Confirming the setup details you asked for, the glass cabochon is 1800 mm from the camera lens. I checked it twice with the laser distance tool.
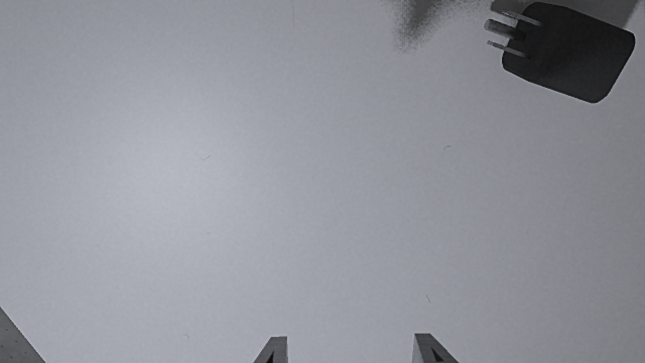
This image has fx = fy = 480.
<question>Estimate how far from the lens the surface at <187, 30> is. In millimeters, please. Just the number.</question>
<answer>205</answer>
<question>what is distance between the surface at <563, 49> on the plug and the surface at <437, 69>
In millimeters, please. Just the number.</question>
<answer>54</answer>
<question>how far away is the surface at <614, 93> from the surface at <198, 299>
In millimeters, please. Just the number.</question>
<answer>237</answer>
